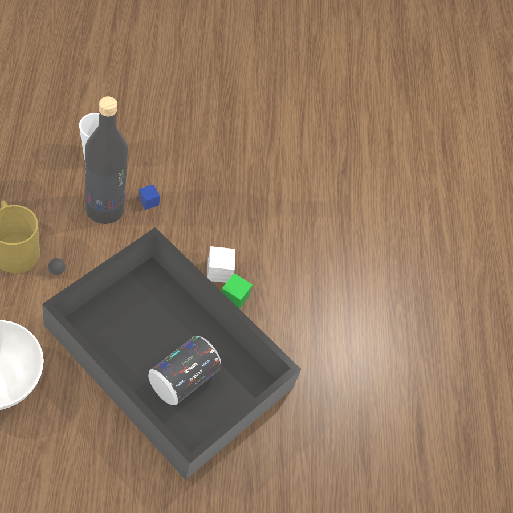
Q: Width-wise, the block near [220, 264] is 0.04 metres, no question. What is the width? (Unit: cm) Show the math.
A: True size: about 4.0 cm (from the question)
There's nothing to calculate: the width is 4.0 cm.
